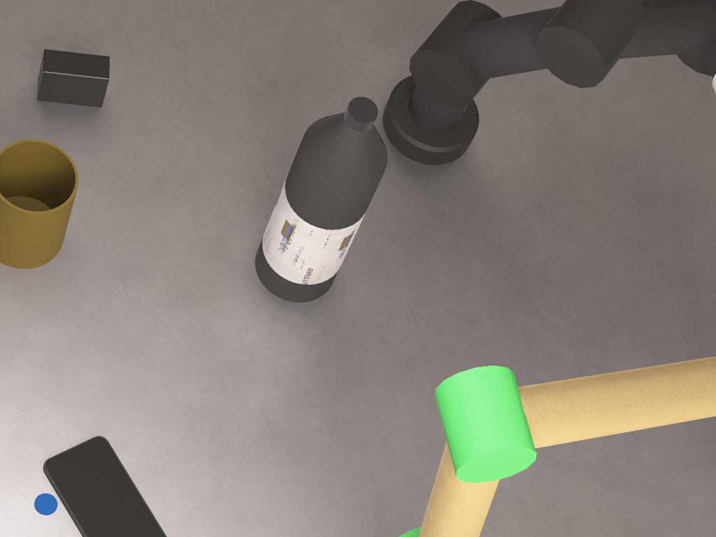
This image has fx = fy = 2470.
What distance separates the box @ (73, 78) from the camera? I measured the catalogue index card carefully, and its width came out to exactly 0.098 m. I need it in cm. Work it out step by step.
Actual span ≈ 7.3 cm
Edges: (39, 74), (107, 82)
Apparent span = √((107 - 39)² + (82 - 74)²) = 68 px
Distance = focal length × actual span / apparent span = 2470 × 7.3 / 68 = 265.2 cm
